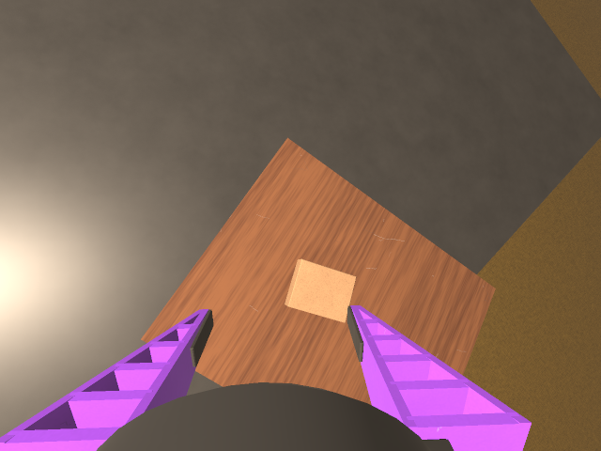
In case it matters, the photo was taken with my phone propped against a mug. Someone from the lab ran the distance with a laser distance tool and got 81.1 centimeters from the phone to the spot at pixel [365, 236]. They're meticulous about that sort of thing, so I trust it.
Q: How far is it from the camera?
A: 81.1 centimeters.
